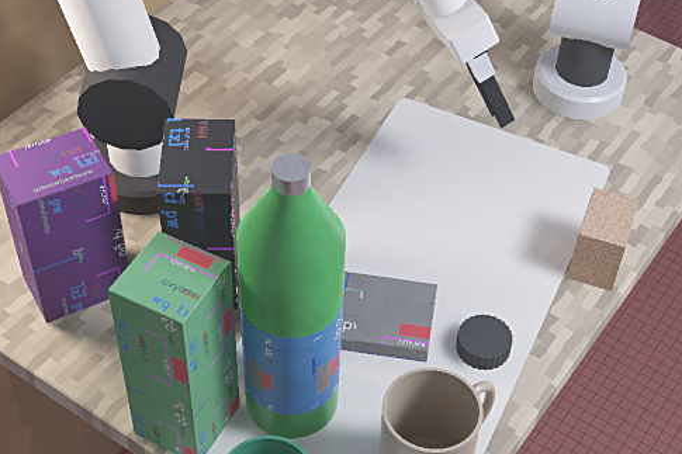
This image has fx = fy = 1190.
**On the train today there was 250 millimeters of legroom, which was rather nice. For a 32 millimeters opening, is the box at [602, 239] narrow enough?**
No

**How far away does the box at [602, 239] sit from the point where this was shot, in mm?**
Roughly 1194 millimeters

